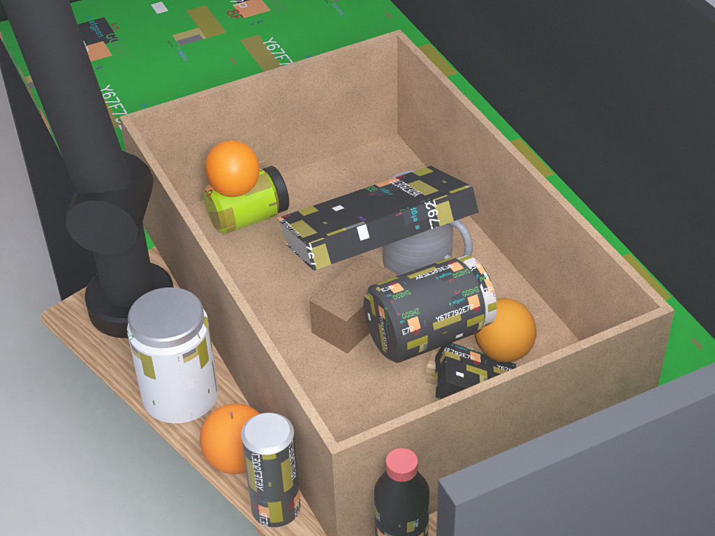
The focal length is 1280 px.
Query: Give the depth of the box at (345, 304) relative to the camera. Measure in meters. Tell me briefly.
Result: Close to 1.51 m.
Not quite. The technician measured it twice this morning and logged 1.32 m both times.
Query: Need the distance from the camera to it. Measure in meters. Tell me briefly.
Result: 1.32 m.
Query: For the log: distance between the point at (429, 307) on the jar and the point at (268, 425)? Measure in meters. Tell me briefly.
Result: 0.18 m
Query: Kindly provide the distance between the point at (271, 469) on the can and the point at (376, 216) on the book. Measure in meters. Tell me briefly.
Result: Straight line: 0.27 m.
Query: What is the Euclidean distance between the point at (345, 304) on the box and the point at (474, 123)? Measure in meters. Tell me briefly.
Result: Straight line: 0.25 m.
